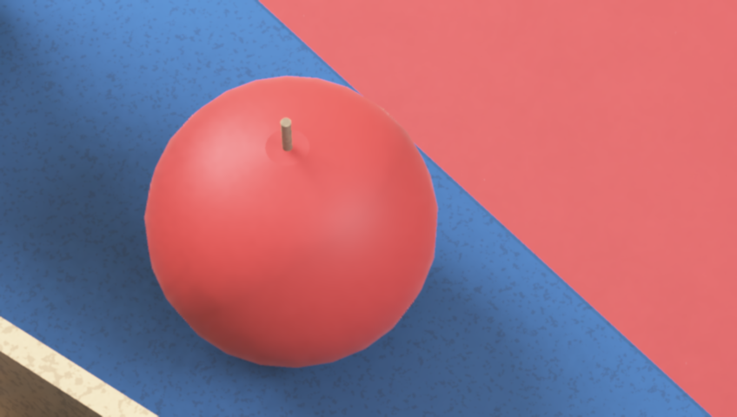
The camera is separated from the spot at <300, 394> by 501 mm.
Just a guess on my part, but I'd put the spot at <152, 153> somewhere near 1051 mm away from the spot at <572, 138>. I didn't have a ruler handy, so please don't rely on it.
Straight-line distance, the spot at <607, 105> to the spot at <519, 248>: 1118 mm.
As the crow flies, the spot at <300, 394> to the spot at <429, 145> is 1111 mm.
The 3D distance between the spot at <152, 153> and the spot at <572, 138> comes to 1093 mm.
